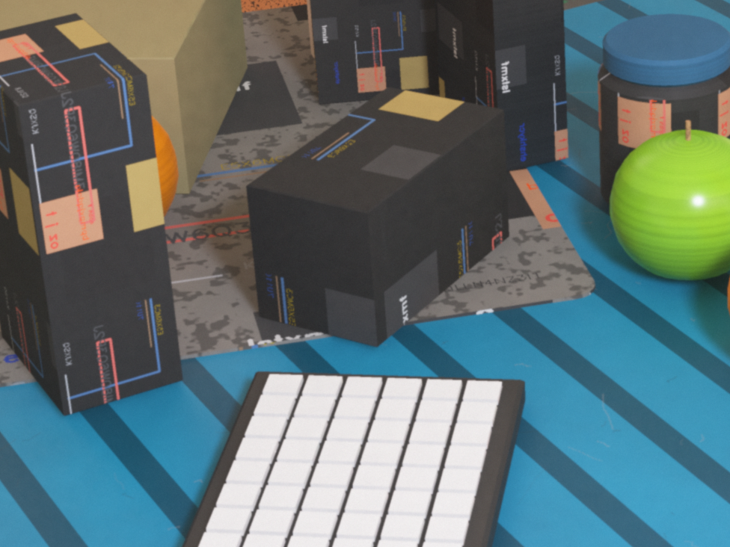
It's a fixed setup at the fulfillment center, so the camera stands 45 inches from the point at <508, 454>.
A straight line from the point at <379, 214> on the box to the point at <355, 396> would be 4 inches long.
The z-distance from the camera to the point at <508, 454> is 45 inches.
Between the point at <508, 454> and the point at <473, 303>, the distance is 6.7 inches.
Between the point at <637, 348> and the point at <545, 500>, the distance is 5.8 inches.
